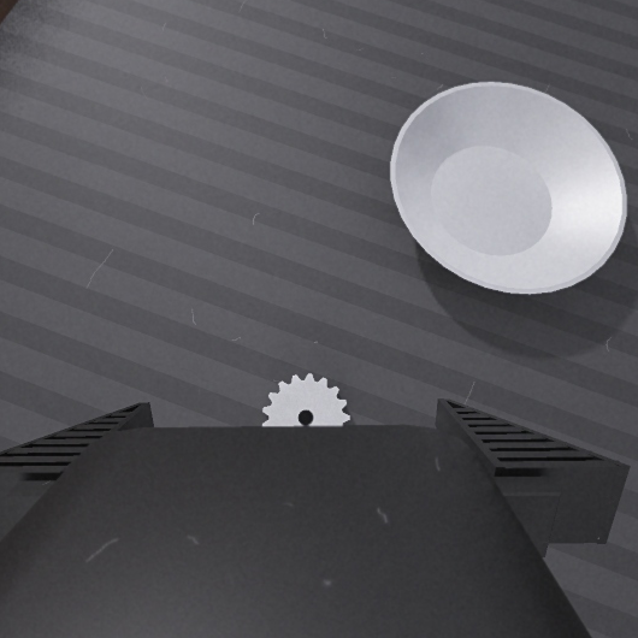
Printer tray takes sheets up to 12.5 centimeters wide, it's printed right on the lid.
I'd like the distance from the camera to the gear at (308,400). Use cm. around 19.9 cm
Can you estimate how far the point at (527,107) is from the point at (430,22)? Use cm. around 11 cm
